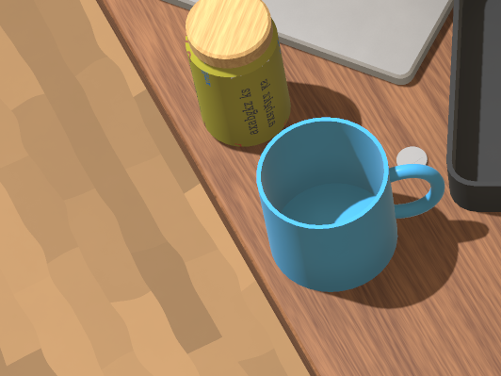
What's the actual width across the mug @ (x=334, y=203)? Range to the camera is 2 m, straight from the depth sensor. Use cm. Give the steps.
Distance from the camera ~ 200.0 cm (from the question)
Edges: (267, 145), (394, 250)
Size in the image = sqrt((394 - 267)**2 + (250 - 145)**2) = 165 px
Focal length ~ 3240 px
Real size = distance from the camera * size in the image / focal length = 200.0 * 165 / 3240 = 10.2 cm
